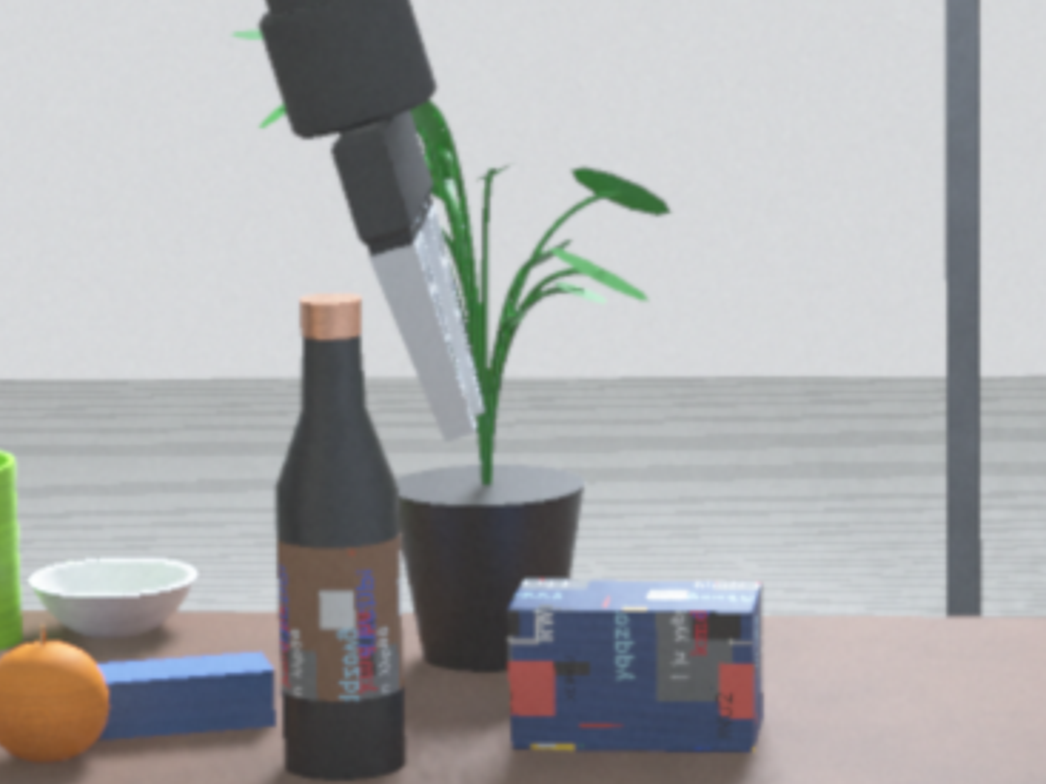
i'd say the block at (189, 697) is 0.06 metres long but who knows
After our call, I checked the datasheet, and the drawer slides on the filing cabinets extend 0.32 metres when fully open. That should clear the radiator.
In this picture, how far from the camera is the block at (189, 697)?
~2.27 metres
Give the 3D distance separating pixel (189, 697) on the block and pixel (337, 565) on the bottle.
~0.15 metres
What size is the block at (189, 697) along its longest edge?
~0.08 metres
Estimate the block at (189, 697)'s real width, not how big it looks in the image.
~0.04 metres
